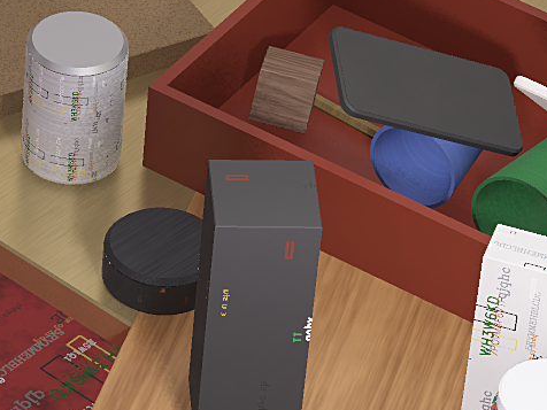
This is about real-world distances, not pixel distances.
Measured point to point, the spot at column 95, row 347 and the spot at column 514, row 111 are 108 centimetres apart.
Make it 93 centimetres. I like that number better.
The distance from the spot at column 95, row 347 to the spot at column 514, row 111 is 108 centimetres.
